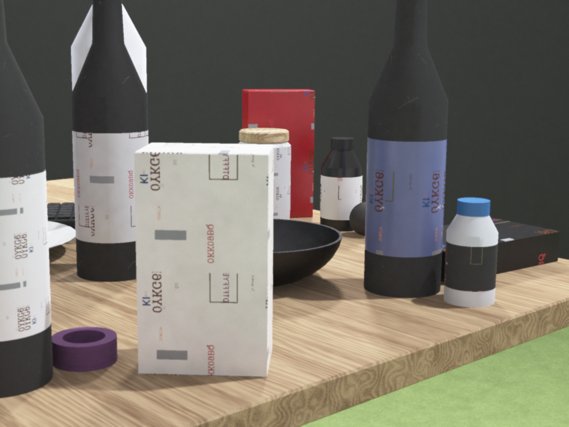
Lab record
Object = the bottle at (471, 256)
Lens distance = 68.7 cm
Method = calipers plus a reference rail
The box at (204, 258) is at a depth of 53.1 cm.
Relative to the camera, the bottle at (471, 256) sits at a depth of 68.7 cm.
